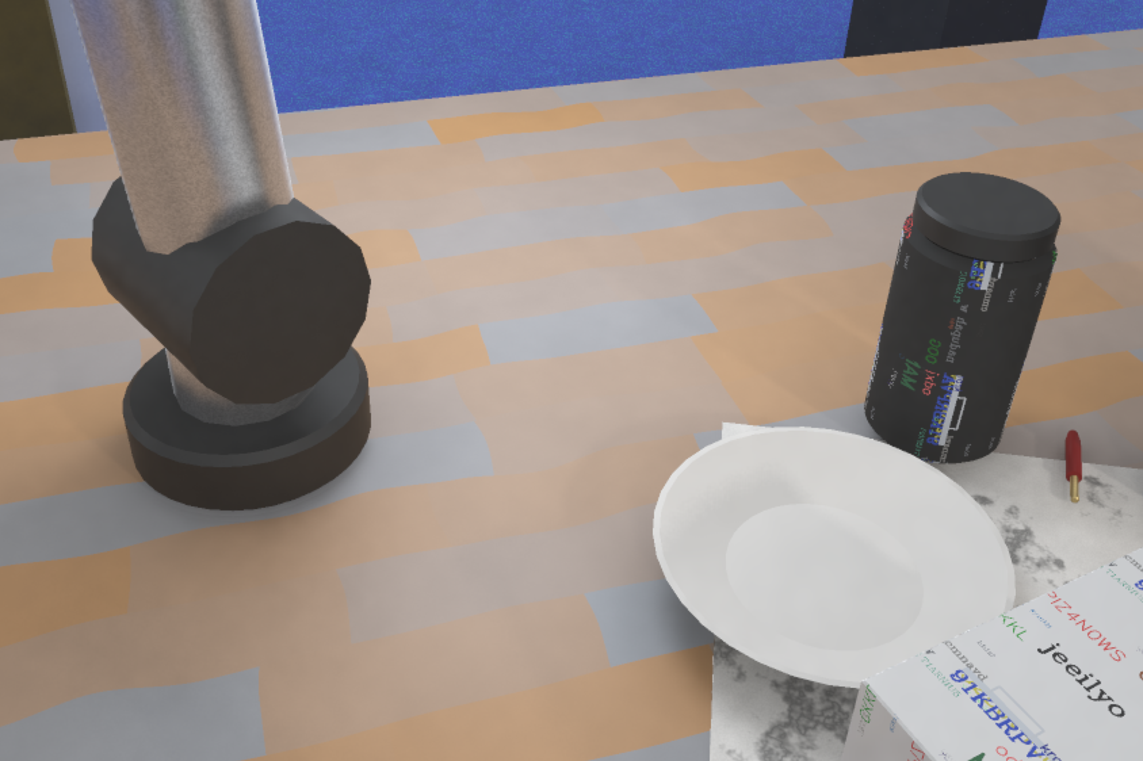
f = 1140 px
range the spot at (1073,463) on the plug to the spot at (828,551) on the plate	149 millimeters.
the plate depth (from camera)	526 millimeters.
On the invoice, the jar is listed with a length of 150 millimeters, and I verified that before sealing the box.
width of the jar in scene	71 millimeters.
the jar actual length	150 millimeters.
